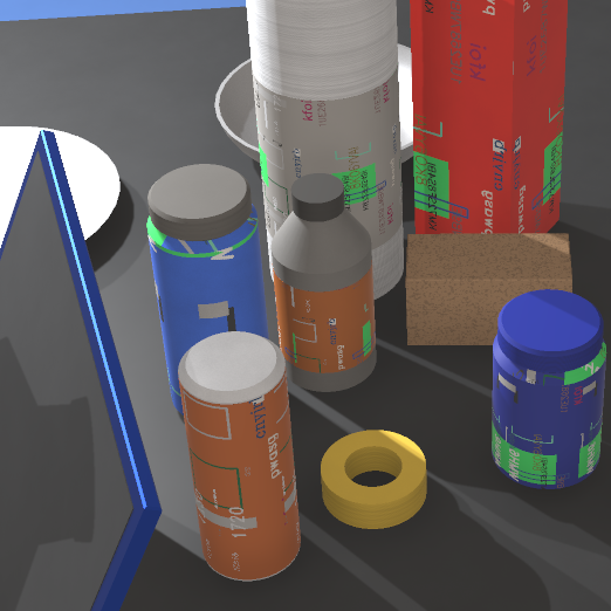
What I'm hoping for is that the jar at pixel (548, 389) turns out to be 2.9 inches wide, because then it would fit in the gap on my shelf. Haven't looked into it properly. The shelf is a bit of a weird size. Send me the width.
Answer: 2.3 inches
